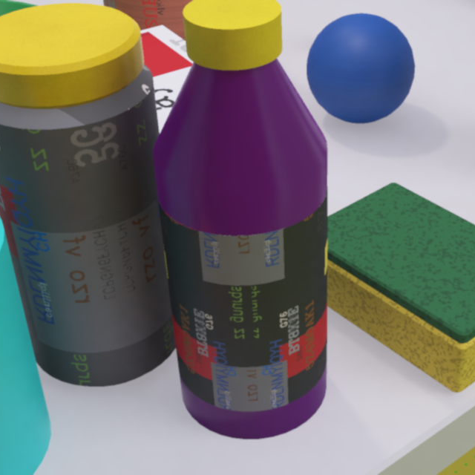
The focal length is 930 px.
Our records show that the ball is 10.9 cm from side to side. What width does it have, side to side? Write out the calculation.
Real size = 10.9 cm (your figure)
No estimate is needed, so the answer is 10.9 cm.
